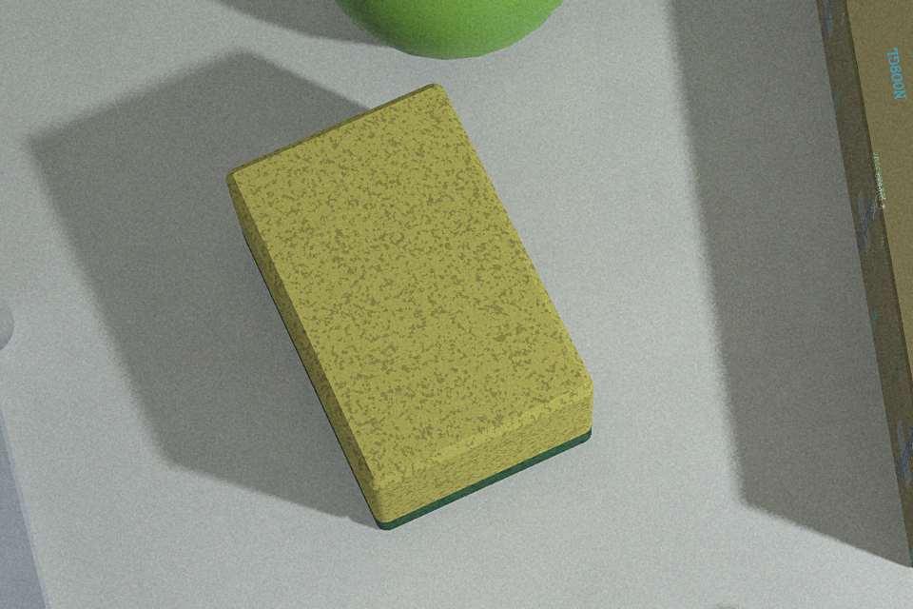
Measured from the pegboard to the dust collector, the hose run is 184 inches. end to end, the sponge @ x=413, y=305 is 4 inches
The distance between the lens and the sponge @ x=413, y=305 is 24 inches.
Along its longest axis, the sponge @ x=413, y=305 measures 4 inches.
